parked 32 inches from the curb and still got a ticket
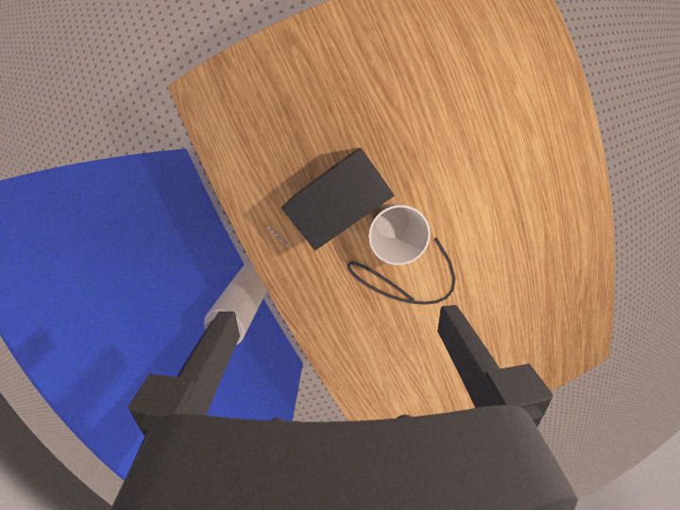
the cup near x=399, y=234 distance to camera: 21.3 inches
